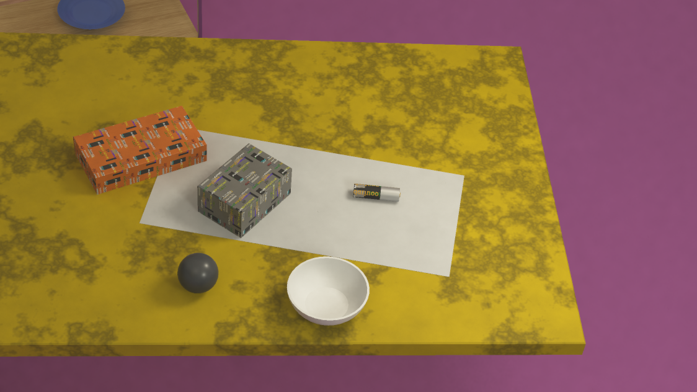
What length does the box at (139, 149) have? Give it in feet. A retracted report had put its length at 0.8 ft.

roughly 0.6 ft

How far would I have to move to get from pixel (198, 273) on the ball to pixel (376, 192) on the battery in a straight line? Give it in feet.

roughly 1.1 ft

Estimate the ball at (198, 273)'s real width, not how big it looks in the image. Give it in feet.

roughly 0.2 ft

